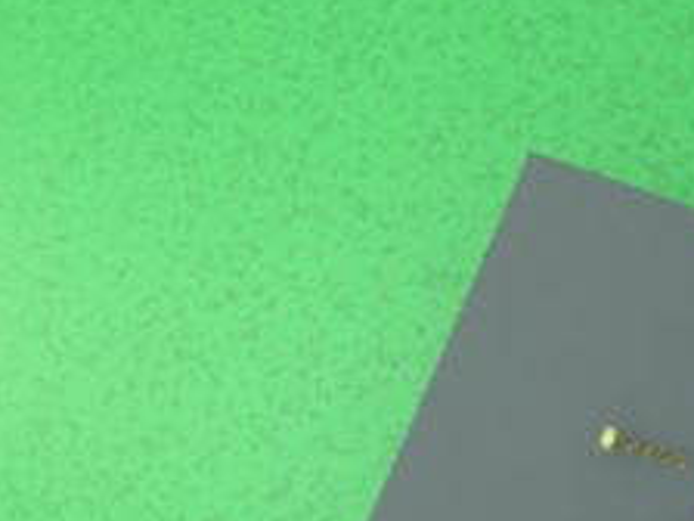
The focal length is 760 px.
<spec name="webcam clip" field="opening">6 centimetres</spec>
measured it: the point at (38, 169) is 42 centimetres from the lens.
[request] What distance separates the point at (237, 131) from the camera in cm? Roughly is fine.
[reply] 38 centimetres
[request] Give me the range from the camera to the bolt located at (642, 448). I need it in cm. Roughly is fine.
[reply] 23 centimetres
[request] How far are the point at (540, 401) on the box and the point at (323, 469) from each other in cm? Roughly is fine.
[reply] 11 centimetres
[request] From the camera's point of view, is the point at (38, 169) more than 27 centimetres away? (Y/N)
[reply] Y
